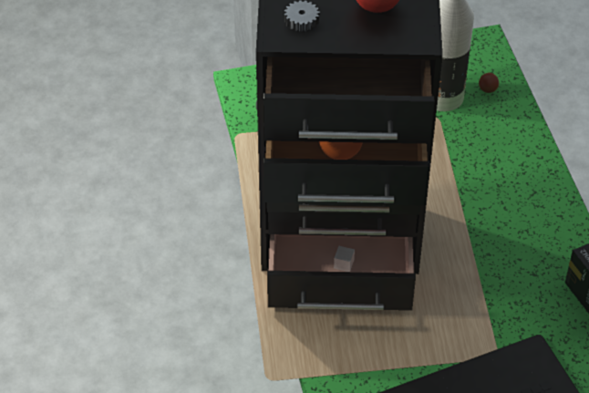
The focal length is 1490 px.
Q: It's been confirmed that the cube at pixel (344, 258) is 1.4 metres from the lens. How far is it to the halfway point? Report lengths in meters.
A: 0.7 metres.
